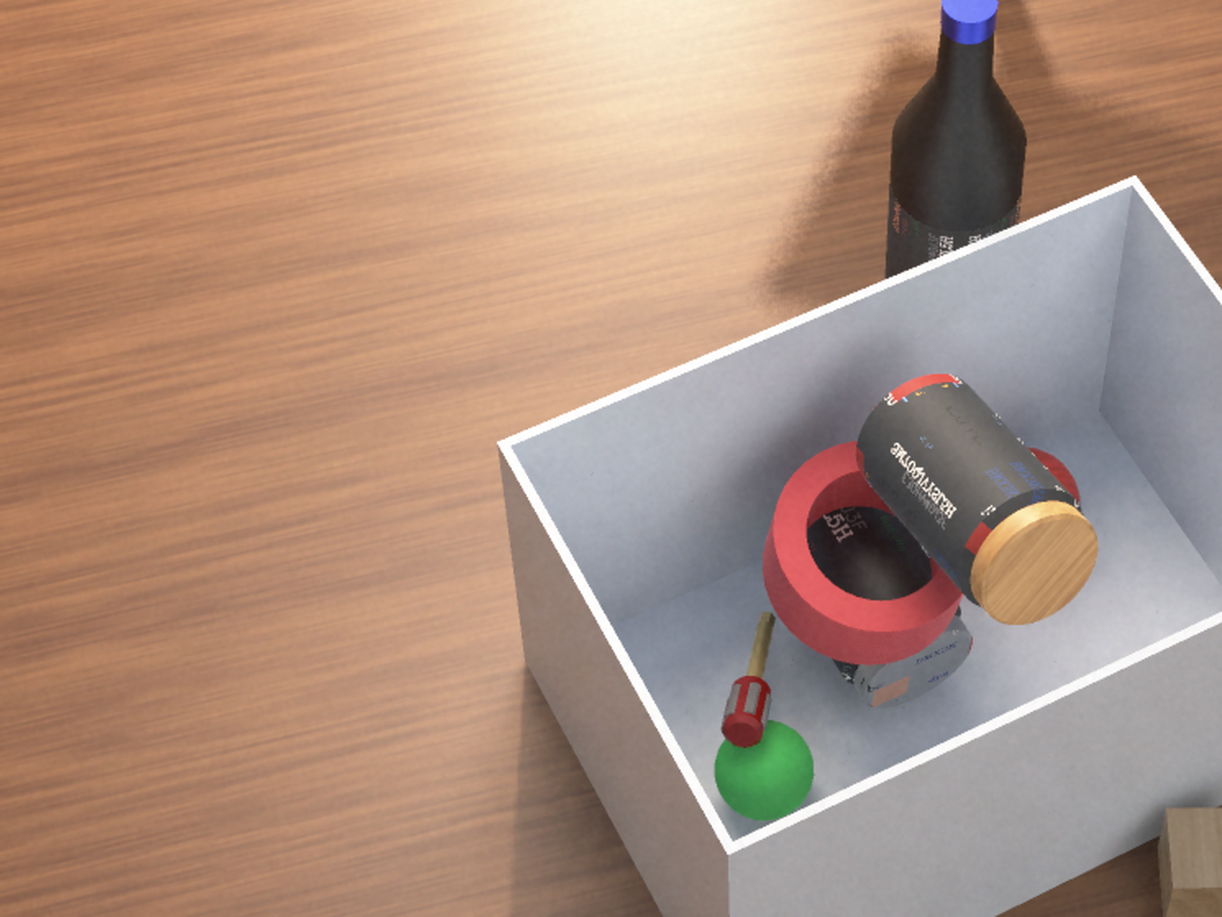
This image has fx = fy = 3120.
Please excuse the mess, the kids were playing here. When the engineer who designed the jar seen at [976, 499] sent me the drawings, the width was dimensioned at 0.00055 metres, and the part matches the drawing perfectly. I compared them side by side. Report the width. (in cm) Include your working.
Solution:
0.00055 metres can't be right, so I'll go by the picture.
Depth ≈ 158.4 cm
Edges: (923, 548), (1030, 451)
Size in pixels = √((1030 − 923)² + (548 − 451)²) = 144 px
Real size = depth × size in pixels ÷ focal length = 158.4 × 144 ÷ 3120 = 7.3 cm
